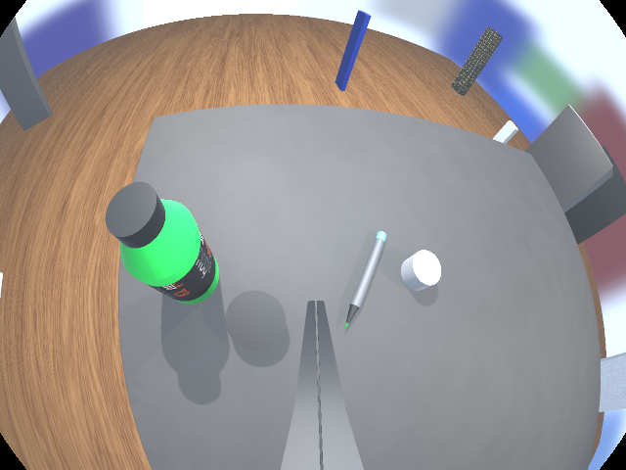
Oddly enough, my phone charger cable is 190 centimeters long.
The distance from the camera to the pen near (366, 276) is 20 centimeters.
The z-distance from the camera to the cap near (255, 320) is 15.7 centimeters.
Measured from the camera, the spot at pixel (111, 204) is 8.1 centimeters away.
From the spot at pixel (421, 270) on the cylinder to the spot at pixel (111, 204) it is 23.5 centimeters.
